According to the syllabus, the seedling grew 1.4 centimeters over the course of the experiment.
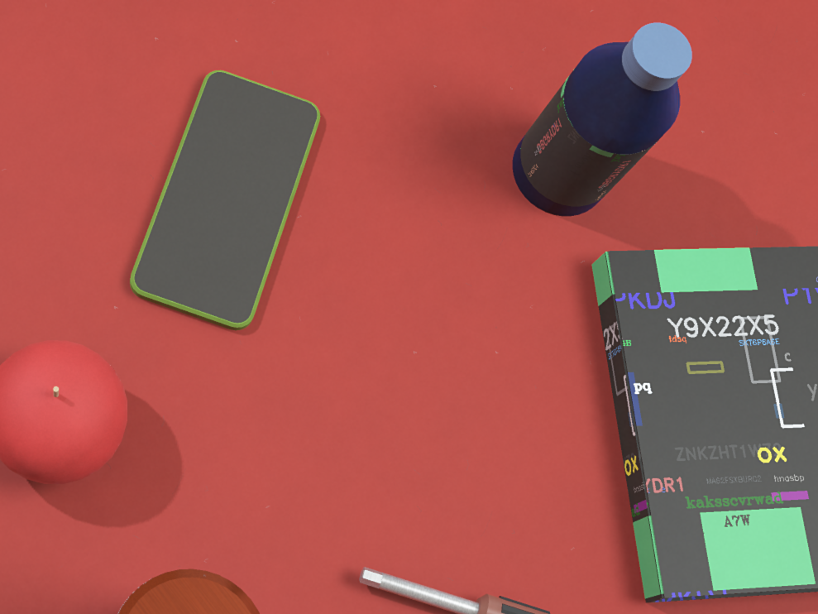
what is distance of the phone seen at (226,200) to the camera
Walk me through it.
Real span ≈ 6.9 cm
Opposite edges: (166, 178), (285, 221)
Span in the image = √((285 - 166)² + (221 - 178)²) = 127 px
Focal length ≈ 1370 px
Depth = focal length × real span / span in the image = 1370 × 6.9 / 127 = 74.4 cm
